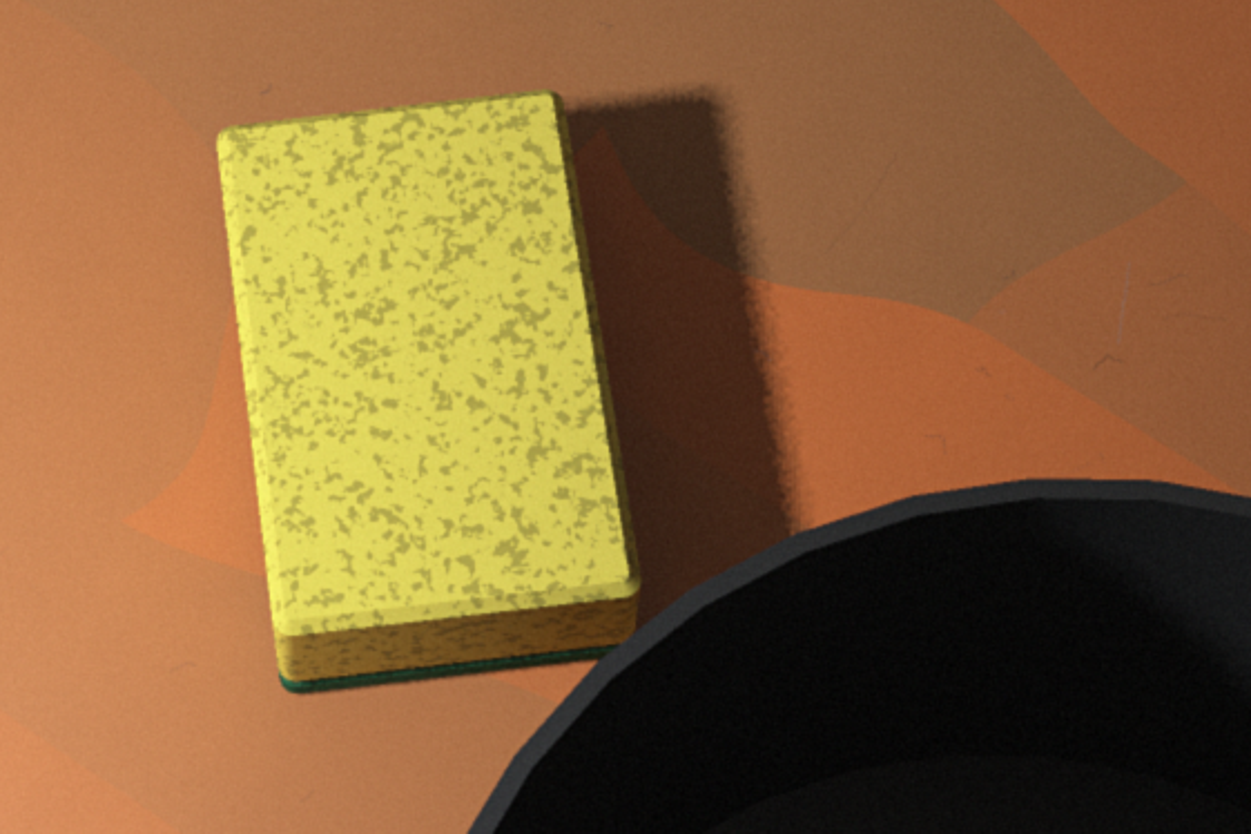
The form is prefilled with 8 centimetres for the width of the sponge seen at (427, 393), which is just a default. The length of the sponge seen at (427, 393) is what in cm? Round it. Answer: Approximately 10 centimetres.
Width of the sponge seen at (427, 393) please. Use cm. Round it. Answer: Approximately 6 centimetres.
